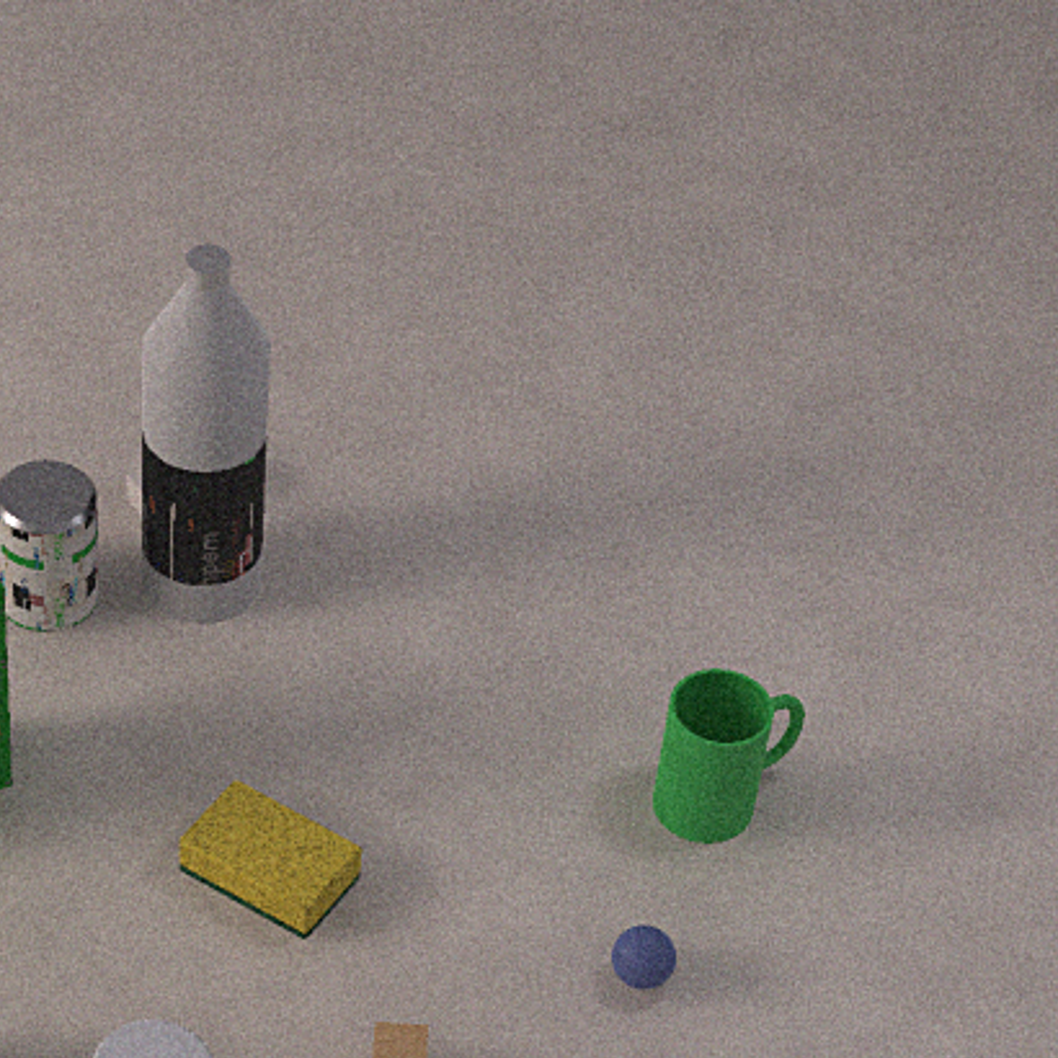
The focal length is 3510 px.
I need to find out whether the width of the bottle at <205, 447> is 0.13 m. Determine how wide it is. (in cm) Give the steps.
Depth ≈ 243.5 cm
Edge pixels: (143, 434), (267, 434)
Apparent size = 267 - 143 = 124 px
Real size = depth * apparent size / focal length = 243.5 * 124 / 3510 = 8.6 cm
